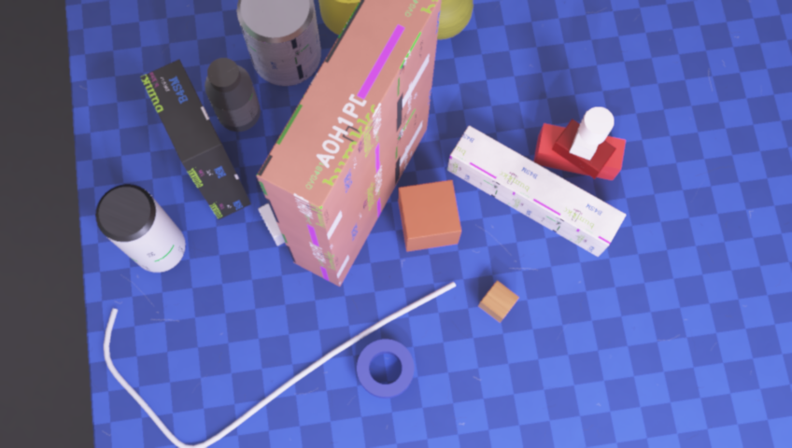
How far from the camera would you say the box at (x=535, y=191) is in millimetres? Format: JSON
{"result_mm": 930}
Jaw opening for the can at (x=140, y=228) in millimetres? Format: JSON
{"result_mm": 50}
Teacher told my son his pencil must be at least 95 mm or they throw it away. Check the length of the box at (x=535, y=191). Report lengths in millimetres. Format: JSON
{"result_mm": 175}
